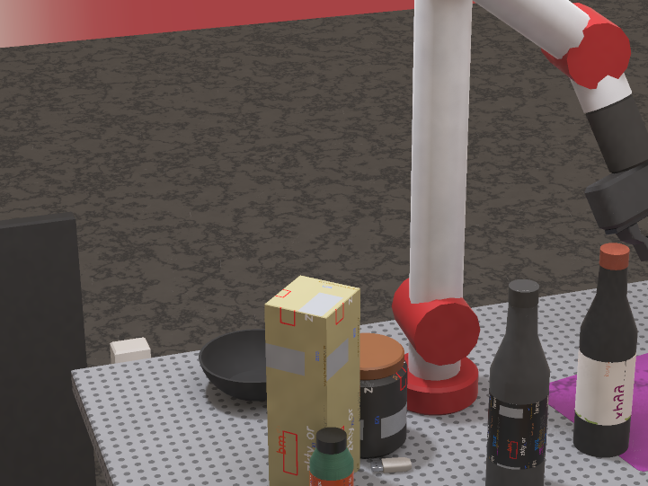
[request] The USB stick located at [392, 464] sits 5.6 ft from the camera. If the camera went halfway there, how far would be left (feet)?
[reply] 2.8 ft.
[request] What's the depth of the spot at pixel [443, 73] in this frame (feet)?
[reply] 5.5 ft.
